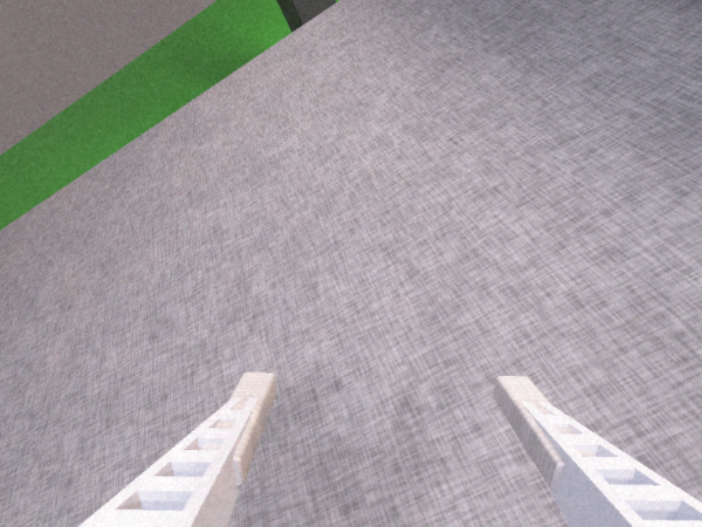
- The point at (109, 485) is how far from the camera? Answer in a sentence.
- I'd say 24 centimetres.
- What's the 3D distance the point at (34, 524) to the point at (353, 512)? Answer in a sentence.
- It's about 29 centimetres.
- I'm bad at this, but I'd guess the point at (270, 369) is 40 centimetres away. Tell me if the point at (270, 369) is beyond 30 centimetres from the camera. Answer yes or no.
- no
